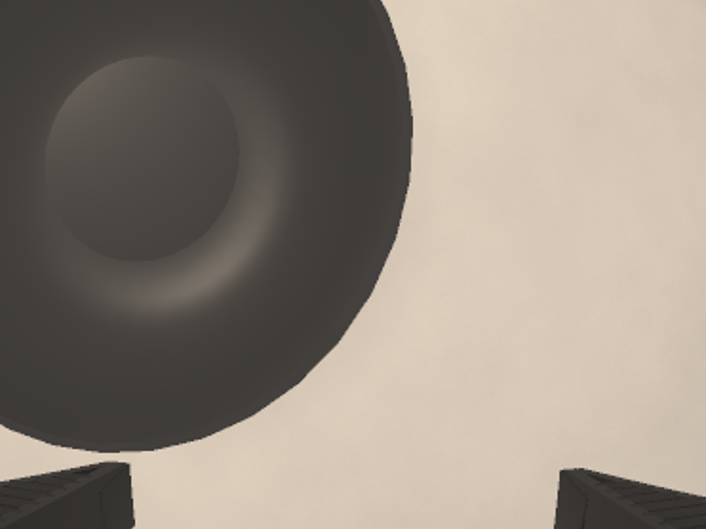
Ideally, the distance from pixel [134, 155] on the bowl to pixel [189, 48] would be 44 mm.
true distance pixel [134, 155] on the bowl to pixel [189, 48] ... 41 mm
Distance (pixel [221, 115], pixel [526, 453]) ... 160 mm
